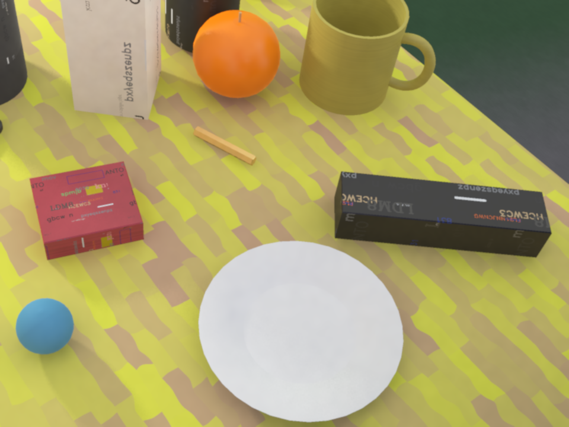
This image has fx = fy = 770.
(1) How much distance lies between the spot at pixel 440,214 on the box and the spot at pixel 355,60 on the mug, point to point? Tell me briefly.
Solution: It comes to 165 millimetres.
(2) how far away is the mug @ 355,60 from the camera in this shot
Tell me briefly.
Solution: Close to 702 millimetres.
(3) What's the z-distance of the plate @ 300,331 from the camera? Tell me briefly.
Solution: Roughly 594 millimetres.
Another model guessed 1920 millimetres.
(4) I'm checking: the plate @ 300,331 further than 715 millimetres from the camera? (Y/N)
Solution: N
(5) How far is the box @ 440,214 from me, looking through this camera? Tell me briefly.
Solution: I'd say 641 millimetres.
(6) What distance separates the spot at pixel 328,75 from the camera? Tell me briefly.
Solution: 724 millimetres.
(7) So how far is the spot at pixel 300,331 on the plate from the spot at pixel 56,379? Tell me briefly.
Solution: Around 183 millimetres.
